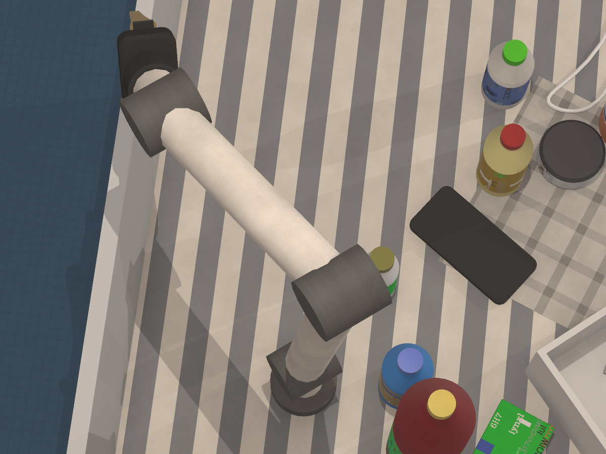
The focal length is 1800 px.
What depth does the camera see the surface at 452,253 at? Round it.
2.3 metres

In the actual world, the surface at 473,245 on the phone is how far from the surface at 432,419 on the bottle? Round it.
0.4 metres

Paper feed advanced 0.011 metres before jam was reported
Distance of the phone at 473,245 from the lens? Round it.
2.3 metres

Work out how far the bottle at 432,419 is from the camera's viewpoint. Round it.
1.9 metres

